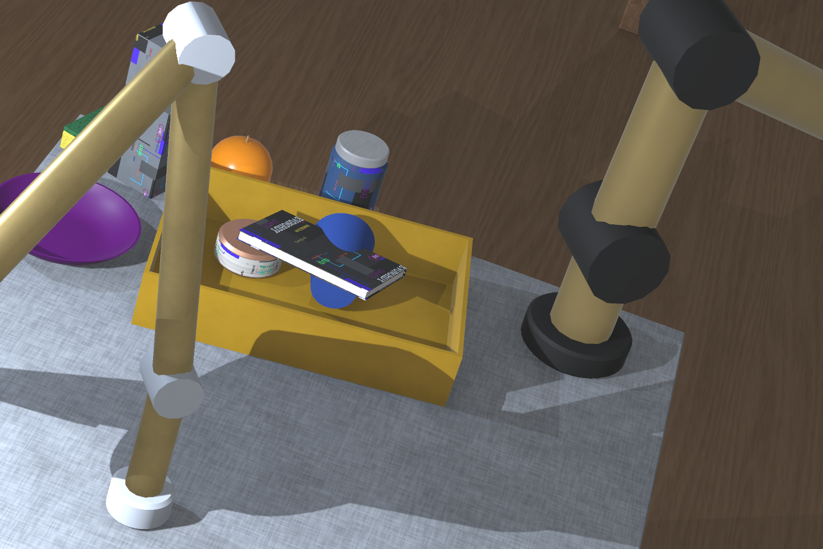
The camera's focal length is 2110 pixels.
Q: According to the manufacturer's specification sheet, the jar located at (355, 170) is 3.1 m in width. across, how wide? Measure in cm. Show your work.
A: 3.1 m can't be right, so I'll go by the picture.
Depth ≈ 267.5 cm
Endpoints: (329, 160), (384, 176)
Span in pixels = √((384 - 329)² + (176 - 160)²) = 57 px
Actual span = depth · span in pixels / focal length = 267.5 · 57 / 2110 = 7.2 cm
